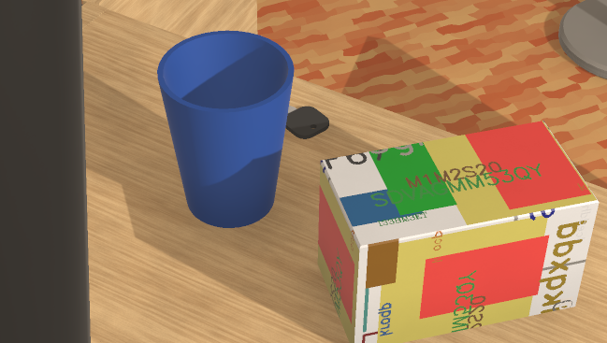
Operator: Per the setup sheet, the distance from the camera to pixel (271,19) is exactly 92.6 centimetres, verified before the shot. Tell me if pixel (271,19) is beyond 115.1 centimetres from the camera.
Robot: no
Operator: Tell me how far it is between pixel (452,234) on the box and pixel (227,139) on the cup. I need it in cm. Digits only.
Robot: 9.7
